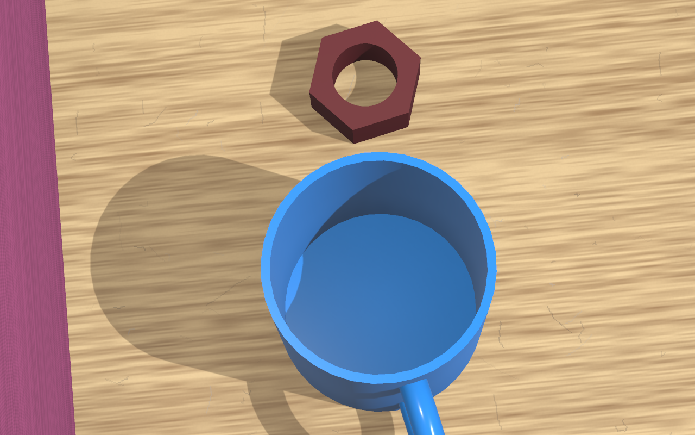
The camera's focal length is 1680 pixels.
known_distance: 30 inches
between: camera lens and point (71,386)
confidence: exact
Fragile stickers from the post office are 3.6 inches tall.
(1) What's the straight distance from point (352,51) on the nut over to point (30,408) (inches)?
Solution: 9 inches
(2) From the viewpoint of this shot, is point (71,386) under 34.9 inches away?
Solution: yes
